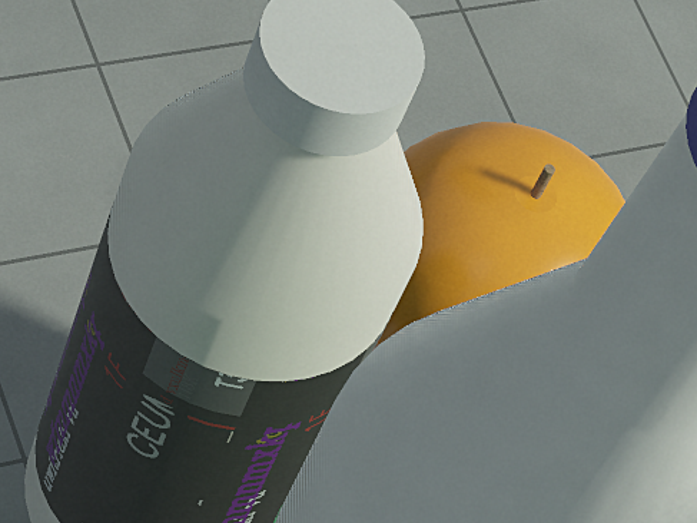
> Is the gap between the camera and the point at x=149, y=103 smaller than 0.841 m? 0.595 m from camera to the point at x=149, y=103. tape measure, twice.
yep
